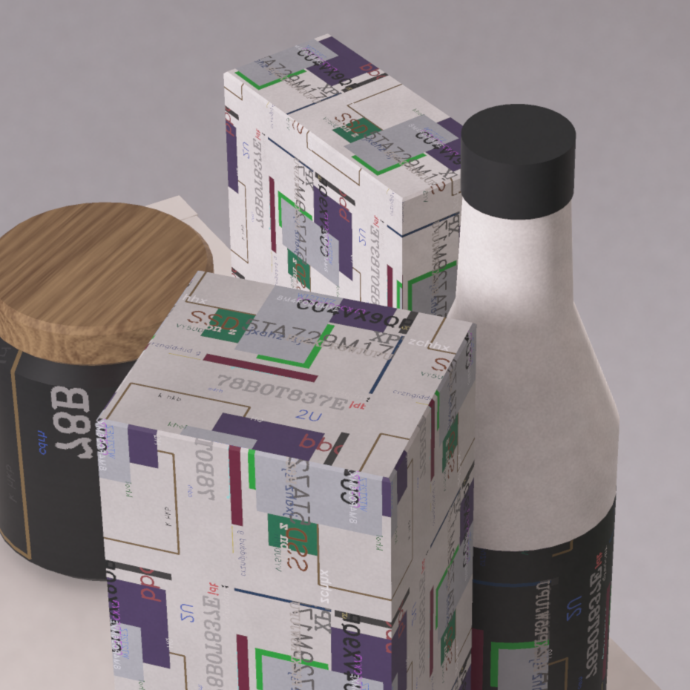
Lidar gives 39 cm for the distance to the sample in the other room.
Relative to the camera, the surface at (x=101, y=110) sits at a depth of 332.6 cm.
